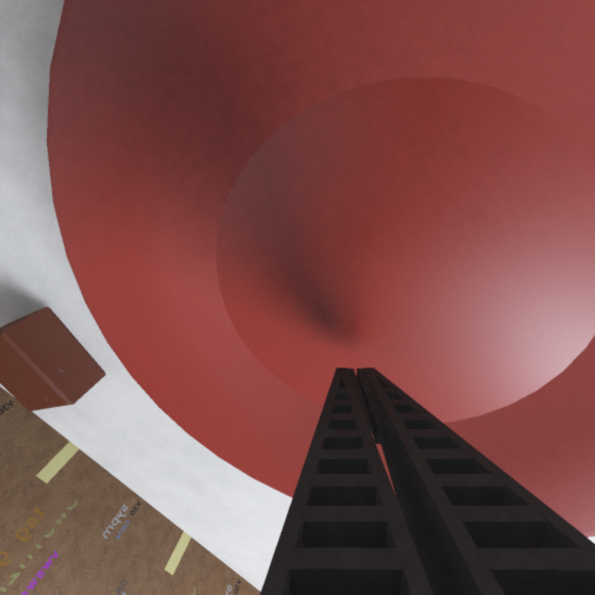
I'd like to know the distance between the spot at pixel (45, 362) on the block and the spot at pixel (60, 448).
37.3 cm
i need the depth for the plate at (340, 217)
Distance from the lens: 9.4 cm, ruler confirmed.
9.4 cm
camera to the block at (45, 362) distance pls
15.4 cm
